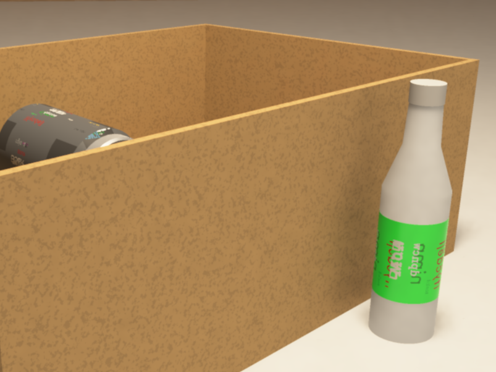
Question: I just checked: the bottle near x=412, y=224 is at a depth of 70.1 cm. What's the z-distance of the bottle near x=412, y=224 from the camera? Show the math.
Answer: Distance = 70.1 cm (from the question)
So the depth is 70.1 cm.
